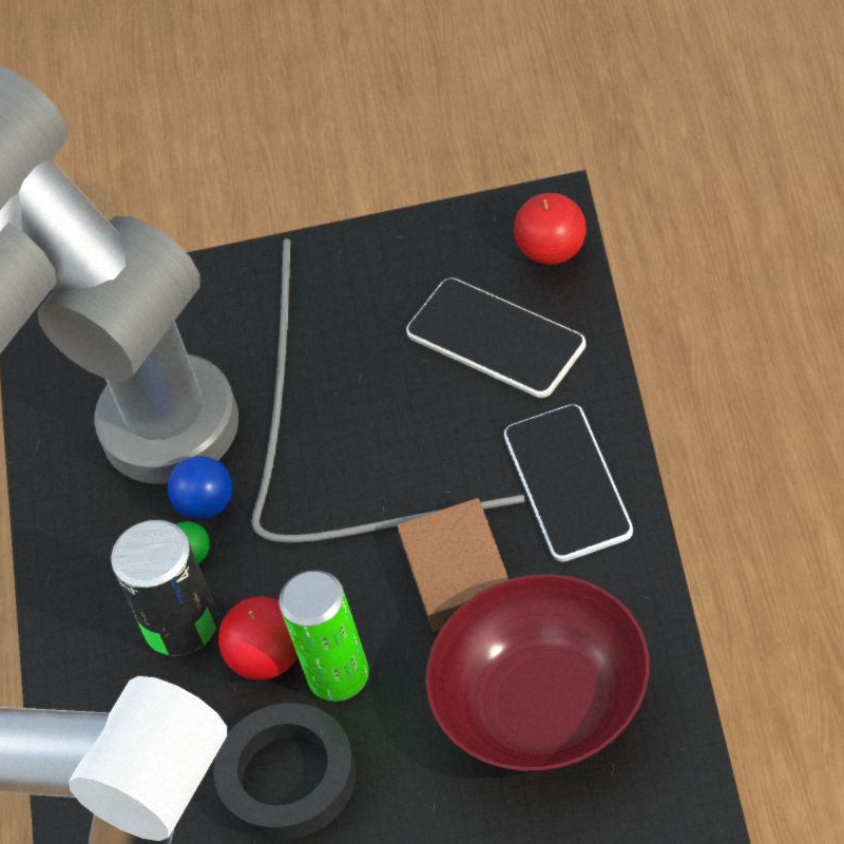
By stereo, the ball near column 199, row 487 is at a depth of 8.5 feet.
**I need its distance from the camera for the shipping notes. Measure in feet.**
8.5

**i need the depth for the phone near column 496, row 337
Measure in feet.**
8.9

